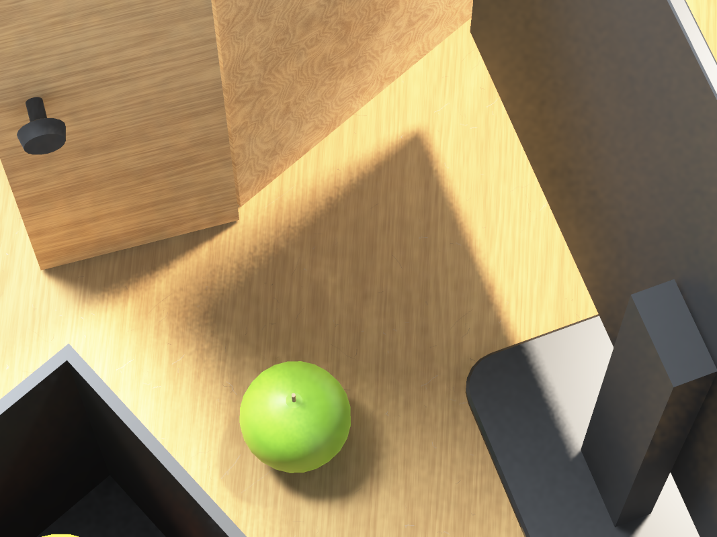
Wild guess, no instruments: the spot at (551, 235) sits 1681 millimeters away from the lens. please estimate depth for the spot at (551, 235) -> 1429 millimeters
